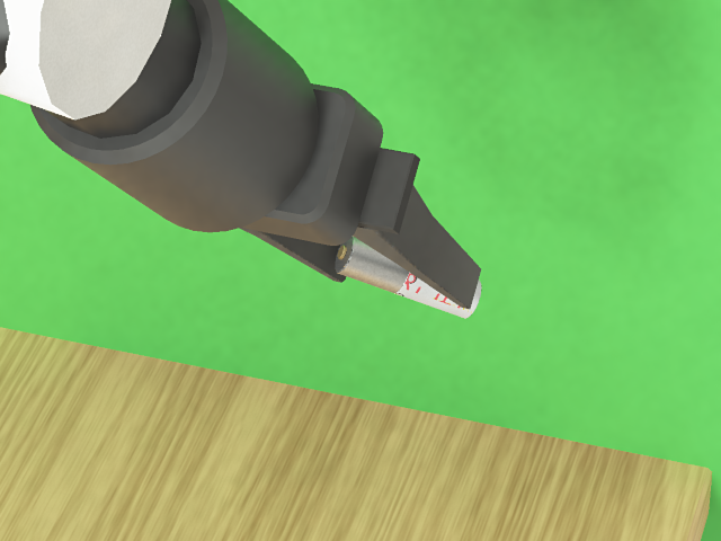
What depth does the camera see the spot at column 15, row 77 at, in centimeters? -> 66.6 cm
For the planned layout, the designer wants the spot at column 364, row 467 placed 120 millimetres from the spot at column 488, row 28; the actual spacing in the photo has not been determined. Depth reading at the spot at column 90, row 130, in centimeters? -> 74.1 cm
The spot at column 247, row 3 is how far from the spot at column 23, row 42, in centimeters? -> 49.8 cm
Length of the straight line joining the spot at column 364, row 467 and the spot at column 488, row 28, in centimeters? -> 22.7 cm
